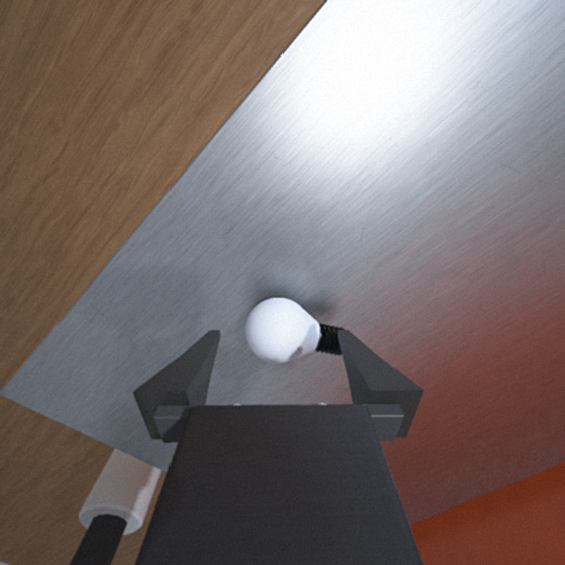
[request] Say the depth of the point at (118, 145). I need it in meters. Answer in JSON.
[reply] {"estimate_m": 0.969}
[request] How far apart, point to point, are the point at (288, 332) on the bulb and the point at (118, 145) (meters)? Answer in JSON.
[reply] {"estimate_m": 1.161}
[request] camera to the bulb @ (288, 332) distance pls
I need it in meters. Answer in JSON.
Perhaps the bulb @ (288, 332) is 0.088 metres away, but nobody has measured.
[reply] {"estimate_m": 0.188}
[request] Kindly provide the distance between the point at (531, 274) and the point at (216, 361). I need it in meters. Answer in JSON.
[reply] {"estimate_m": 0.315}
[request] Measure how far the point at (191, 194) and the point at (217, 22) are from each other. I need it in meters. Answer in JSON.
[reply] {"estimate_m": 1.024}
